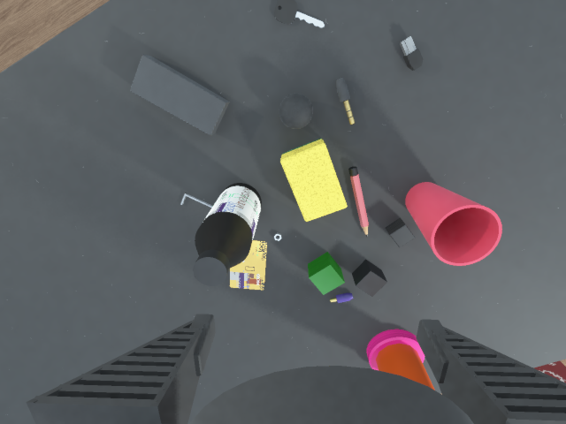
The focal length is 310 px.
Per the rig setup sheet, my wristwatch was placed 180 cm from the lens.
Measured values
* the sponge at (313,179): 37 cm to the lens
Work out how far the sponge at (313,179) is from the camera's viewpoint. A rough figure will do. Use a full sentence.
Measured from the camera, the sponge at (313,179) is 37 cm away.
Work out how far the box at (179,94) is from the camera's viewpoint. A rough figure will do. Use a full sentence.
Seen from the camera, the box at (179,94) lies at a depth of 35 cm.
